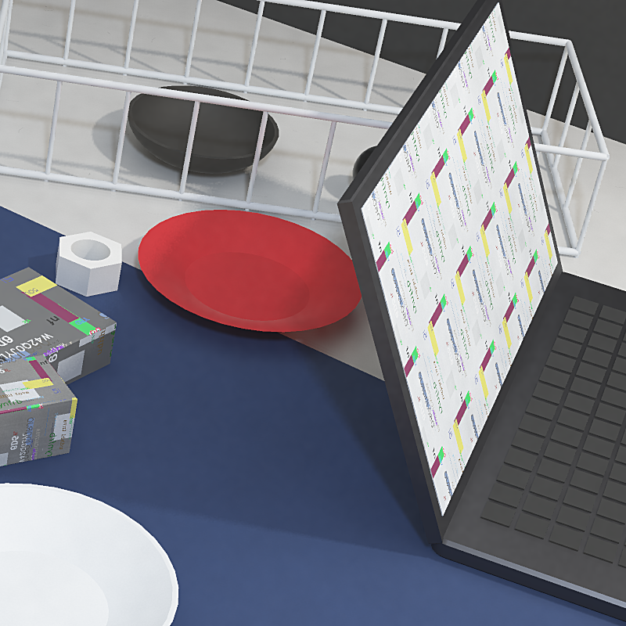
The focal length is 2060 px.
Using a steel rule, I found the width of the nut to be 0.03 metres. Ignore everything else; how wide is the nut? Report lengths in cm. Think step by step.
Physical size: about 3.0 cm (your figure)
There's nothing to calculate: the width is 3.0 cm.
